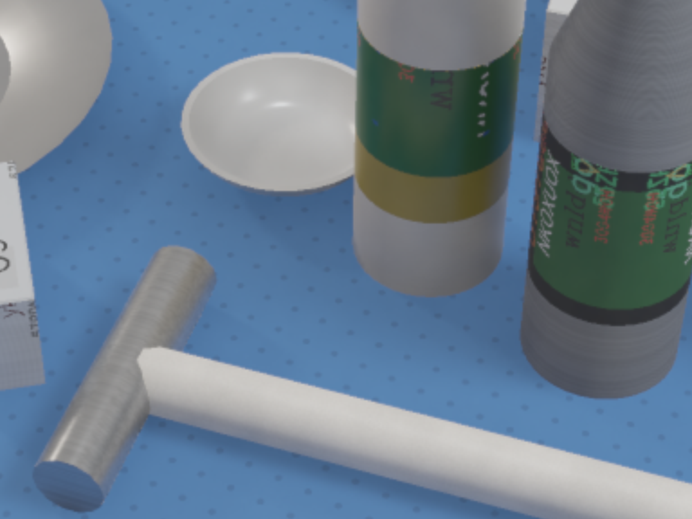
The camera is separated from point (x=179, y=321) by 773 mm.
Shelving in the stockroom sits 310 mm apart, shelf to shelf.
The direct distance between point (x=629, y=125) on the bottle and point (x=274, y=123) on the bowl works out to 231 mm.
